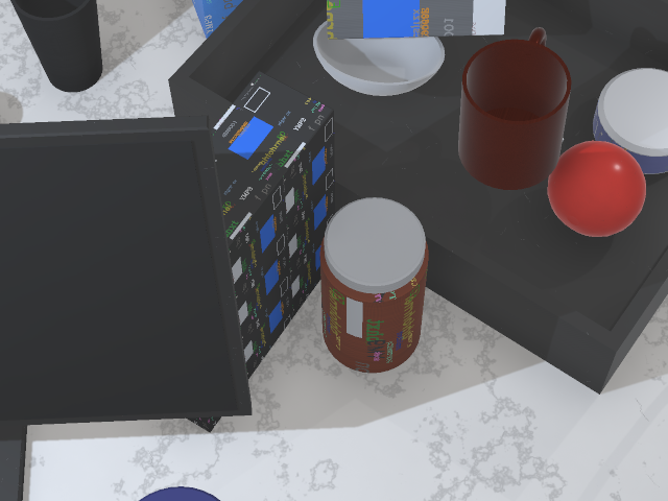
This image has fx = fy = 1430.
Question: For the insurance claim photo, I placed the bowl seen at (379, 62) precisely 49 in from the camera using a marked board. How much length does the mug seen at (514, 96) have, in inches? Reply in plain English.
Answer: 4.8 in.

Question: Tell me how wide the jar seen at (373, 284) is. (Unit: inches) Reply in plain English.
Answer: 3 in wide.

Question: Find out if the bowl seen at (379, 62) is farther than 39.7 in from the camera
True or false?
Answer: True.

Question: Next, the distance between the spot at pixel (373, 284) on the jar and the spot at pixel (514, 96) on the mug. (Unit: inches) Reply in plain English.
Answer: Straight line: 10.2 in.

